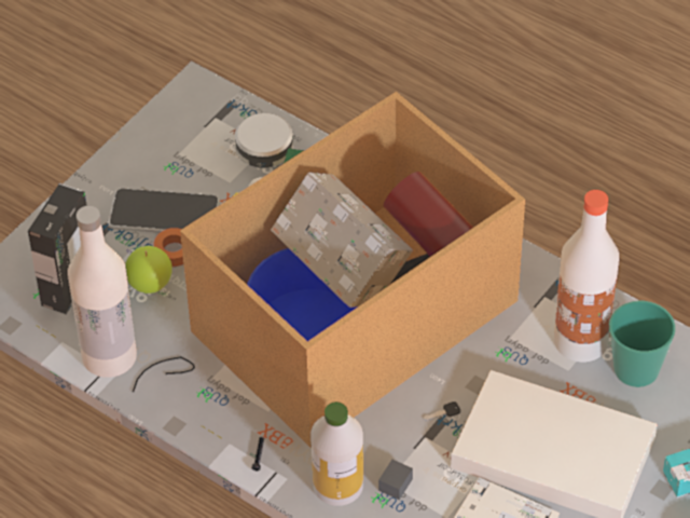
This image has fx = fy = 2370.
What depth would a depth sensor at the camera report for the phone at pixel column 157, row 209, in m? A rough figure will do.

3.4 m

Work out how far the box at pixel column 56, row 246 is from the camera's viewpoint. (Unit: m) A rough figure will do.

3.2 m

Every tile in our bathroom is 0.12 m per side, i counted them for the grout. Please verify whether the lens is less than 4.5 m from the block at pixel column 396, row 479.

yes

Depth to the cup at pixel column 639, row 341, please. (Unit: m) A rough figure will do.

3.3 m

